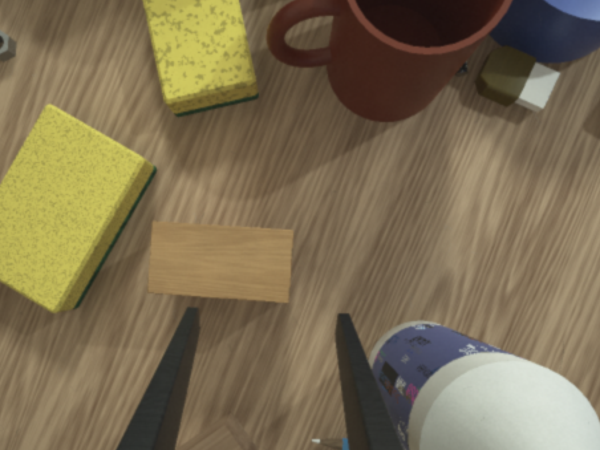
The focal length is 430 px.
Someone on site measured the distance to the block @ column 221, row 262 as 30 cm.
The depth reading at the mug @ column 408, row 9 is 38.6 cm.
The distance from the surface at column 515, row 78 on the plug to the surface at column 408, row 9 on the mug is 10.7 cm.
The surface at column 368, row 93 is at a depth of 33.5 cm.
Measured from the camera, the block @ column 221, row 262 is 30 cm away.
